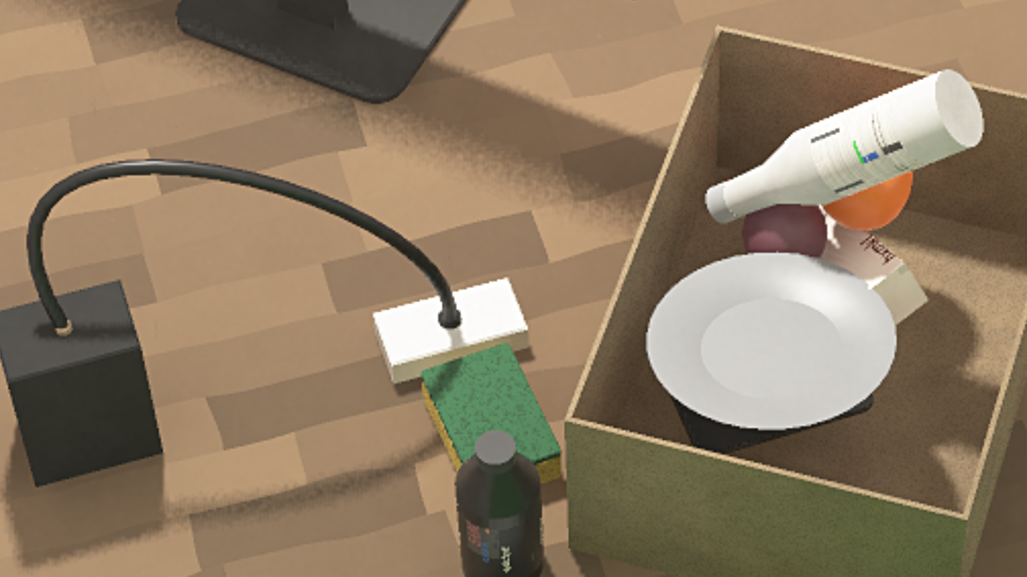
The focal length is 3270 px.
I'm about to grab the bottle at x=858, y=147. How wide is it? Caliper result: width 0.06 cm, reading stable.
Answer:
About 0.06 m, going by the photo. Is 0.06 cm a typo?
